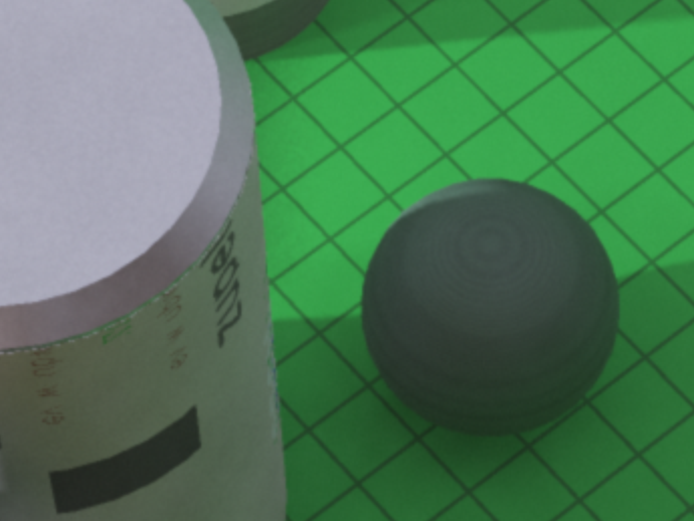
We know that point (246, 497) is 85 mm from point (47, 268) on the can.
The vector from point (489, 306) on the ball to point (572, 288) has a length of 13 mm.
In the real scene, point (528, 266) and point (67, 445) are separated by 98 mm, point to point.
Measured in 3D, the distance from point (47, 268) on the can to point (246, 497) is 85 mm.
